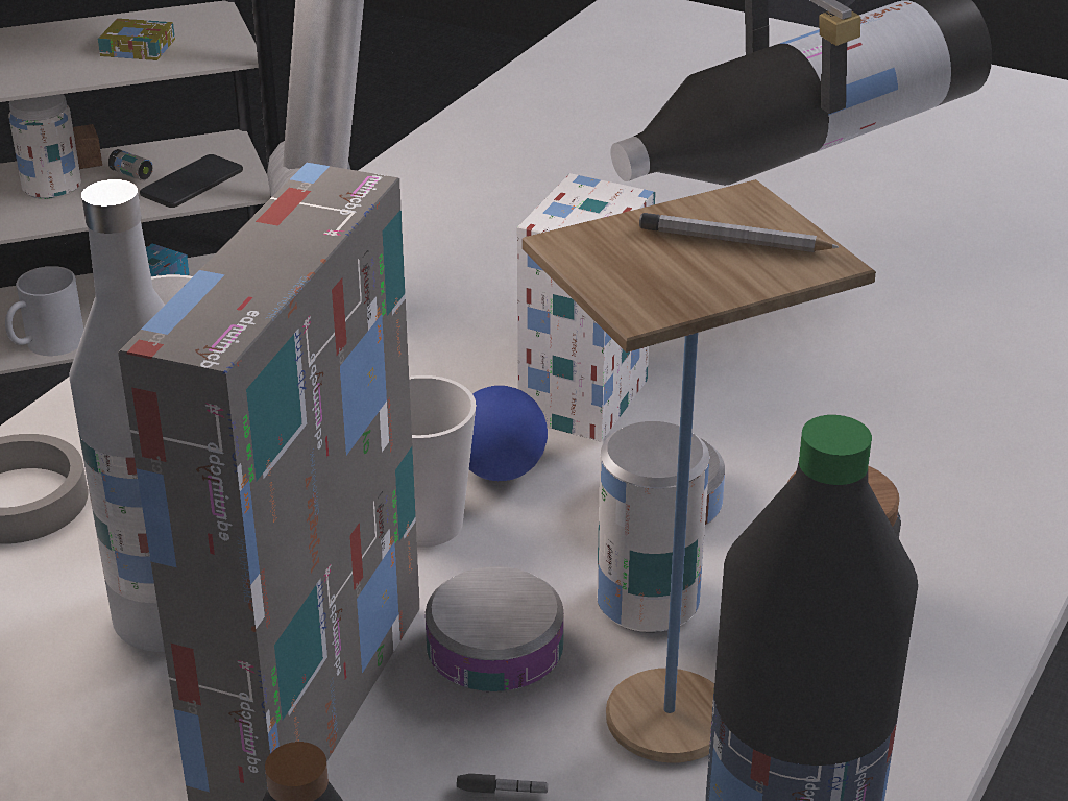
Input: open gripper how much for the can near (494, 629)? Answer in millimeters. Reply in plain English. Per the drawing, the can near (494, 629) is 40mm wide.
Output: Based on your figure, 40mm.
